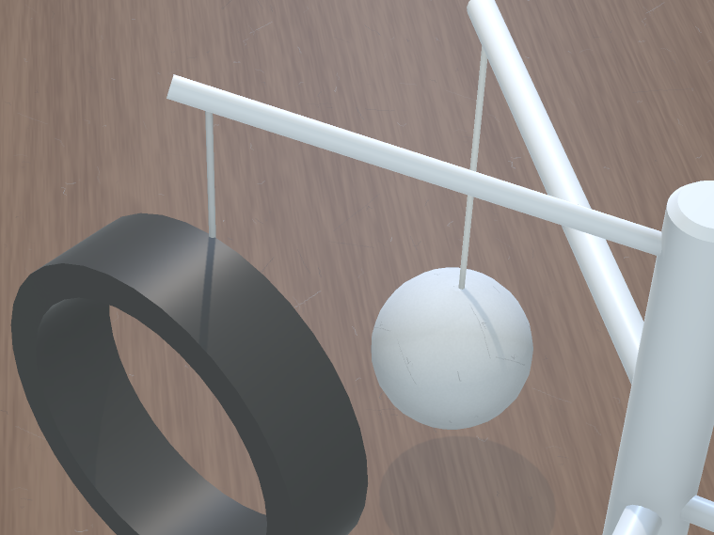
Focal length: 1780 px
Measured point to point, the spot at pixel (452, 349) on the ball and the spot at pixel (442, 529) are 84 mm apart.
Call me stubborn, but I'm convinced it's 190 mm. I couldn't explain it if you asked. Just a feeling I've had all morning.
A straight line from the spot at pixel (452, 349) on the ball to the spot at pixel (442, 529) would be 84 mm long.
